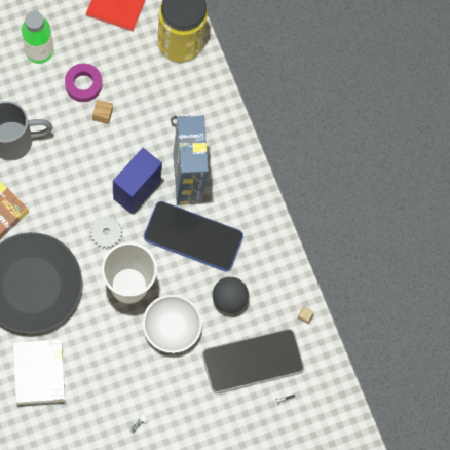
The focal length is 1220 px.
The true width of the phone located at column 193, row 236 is 0.07 metres.
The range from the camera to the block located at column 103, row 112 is 1.97 metres.
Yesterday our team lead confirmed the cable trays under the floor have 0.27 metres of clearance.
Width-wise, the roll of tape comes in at 0.06 metres.
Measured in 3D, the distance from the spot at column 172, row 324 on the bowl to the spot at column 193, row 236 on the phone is 0.14 metres.
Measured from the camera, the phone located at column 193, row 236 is 1.94 metres away.
